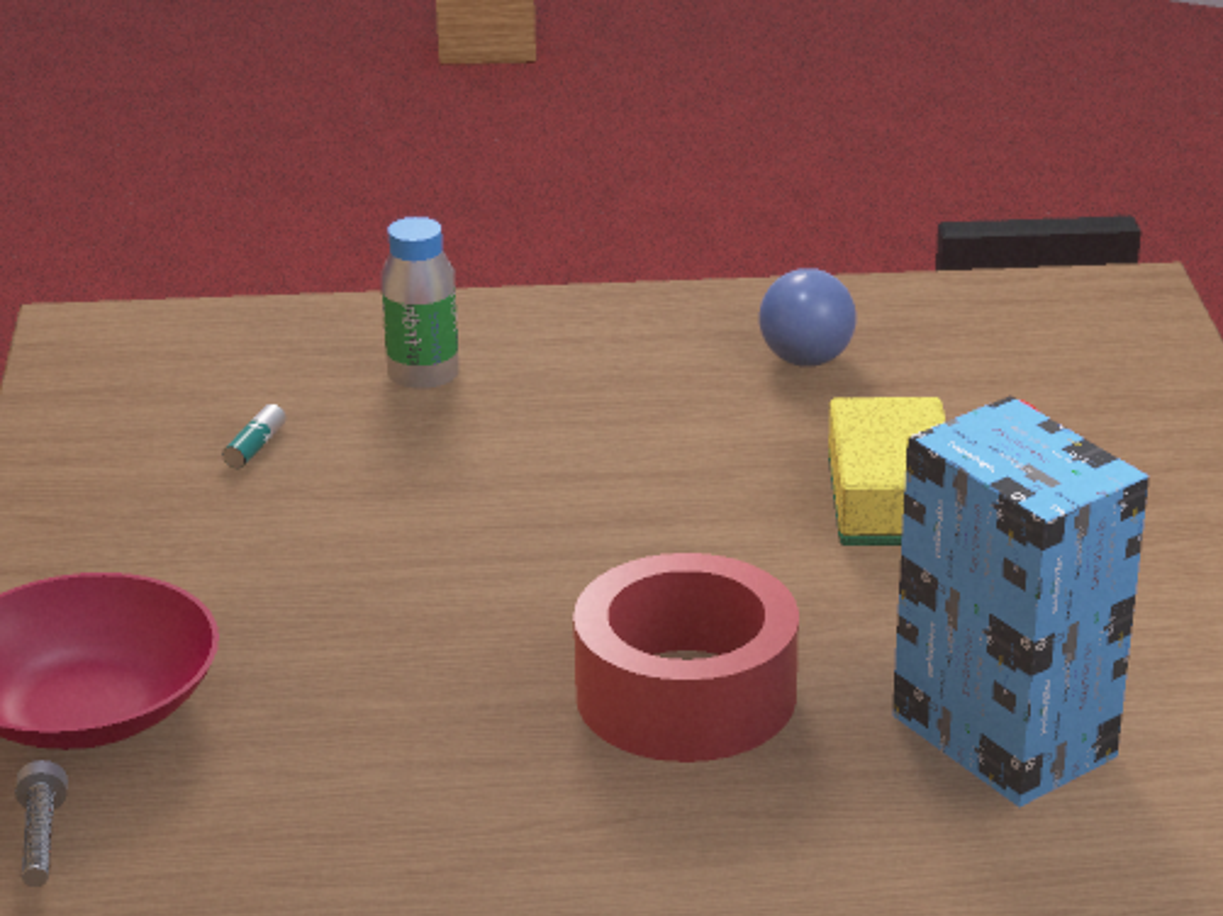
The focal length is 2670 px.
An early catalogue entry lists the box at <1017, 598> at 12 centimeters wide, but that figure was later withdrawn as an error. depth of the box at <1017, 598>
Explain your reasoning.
Real span ≈ 10.8 cm
Opposite edges: (900, 588), (1130, 614)
Span in pixels = √((1130 - 900)² + (614 - 588)²) = 231 px
Depth = focal length · real span / span in pixels = 2670 · 10.8 / 231 = 124.8 cm
